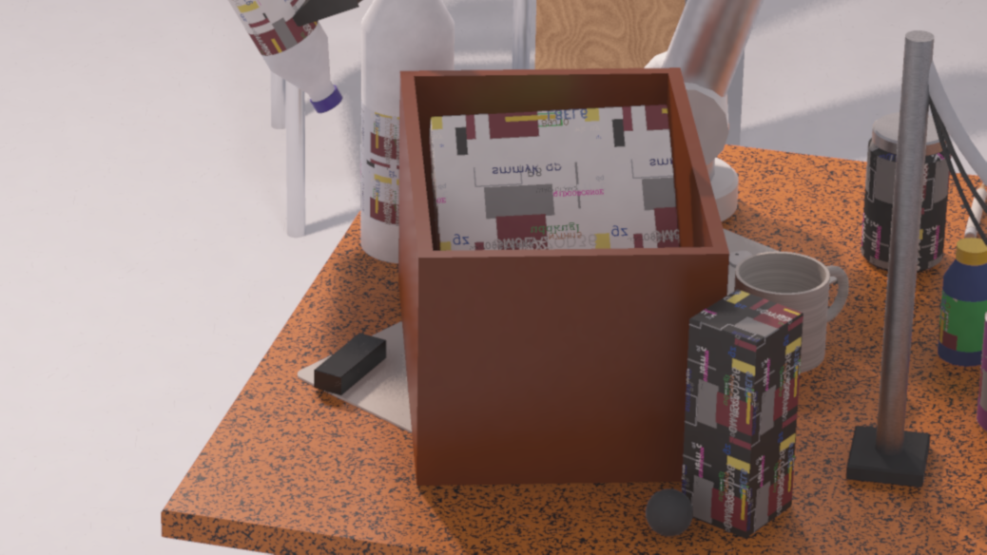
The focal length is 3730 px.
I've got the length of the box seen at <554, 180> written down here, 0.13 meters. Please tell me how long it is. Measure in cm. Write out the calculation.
True size ≈ 13.0 cm (from the question)
No estimate is needed, so the answer is 13.0 cm.
